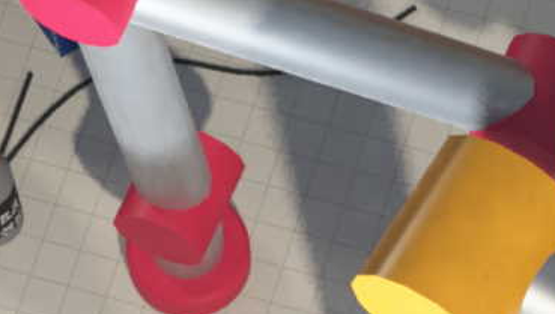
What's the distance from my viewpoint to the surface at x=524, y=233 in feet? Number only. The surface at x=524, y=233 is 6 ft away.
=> 6
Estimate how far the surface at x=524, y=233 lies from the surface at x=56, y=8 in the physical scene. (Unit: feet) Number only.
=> 1.4
